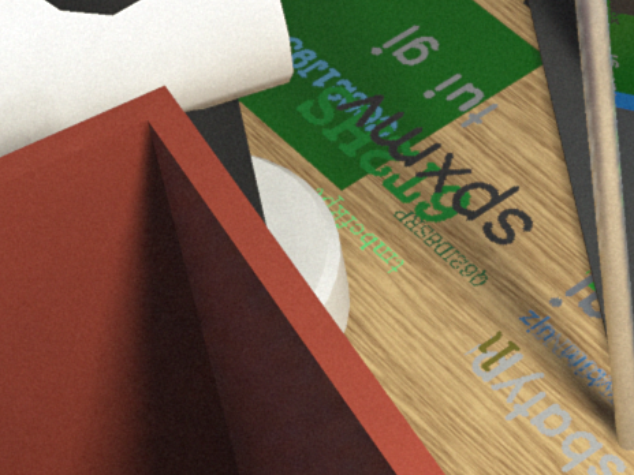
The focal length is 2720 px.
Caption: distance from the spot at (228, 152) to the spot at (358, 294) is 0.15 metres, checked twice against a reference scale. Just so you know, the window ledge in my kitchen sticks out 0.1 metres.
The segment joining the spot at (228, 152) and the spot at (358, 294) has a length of 0.15 metres.
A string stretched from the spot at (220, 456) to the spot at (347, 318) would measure 0.193 metres.
